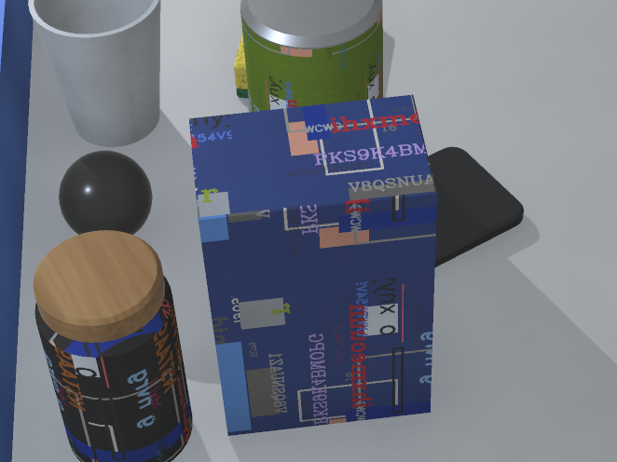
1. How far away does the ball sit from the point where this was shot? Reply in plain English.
The ball sits about 78.6cm away.
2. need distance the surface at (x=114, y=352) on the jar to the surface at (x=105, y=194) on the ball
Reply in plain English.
The distance is about 16.3cm.
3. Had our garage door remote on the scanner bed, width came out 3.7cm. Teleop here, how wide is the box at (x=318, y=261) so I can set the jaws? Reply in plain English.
9.9cm or so.
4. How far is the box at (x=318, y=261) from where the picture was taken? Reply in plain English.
Approximately 64.7cm.
